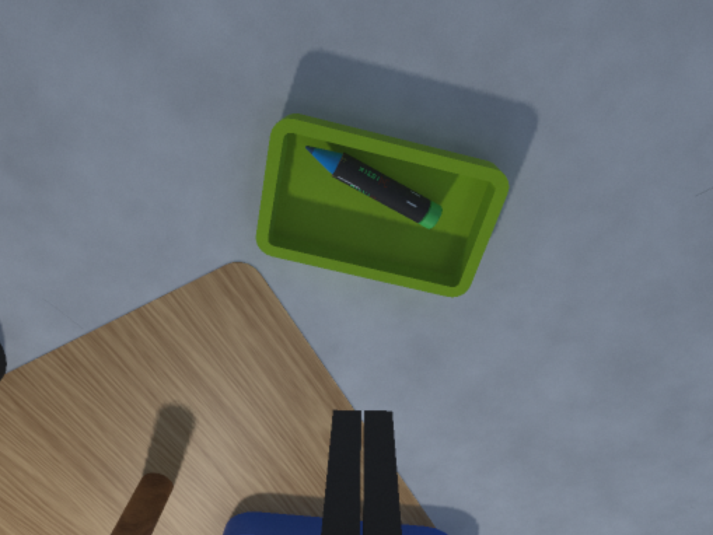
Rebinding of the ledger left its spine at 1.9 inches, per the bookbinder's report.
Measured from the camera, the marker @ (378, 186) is 10.1 inches away.
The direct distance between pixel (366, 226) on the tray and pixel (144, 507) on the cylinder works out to 12 inches.
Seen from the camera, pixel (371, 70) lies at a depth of 9.7 inches.
